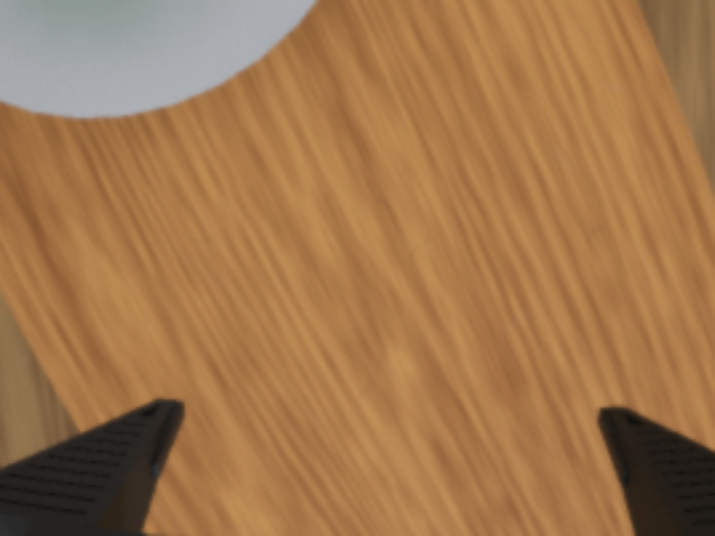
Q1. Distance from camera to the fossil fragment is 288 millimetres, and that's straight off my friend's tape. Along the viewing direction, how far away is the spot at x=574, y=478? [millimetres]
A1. About 322 millimetres

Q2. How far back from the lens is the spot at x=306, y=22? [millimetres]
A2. About 272 millimetres

